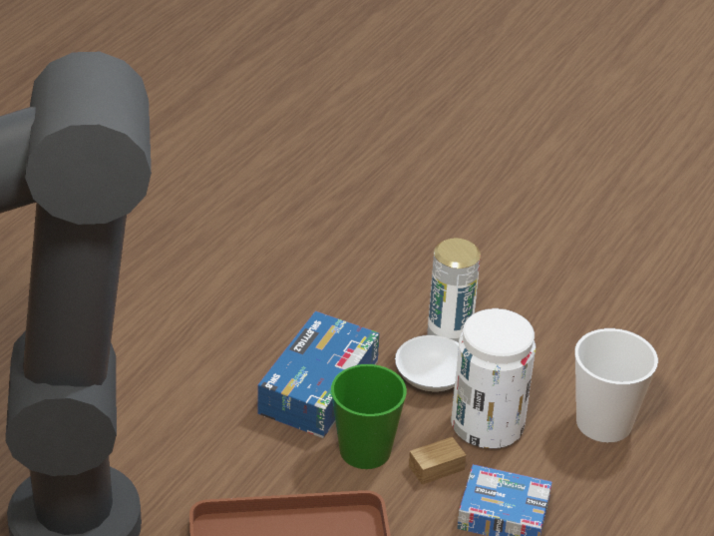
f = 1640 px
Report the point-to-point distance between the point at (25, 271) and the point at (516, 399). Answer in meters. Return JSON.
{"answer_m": 0.65}
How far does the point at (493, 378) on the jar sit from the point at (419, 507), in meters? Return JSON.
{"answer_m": 0.16}
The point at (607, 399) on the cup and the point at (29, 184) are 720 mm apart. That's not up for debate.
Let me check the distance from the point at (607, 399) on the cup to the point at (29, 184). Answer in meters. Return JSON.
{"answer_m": 0.72}
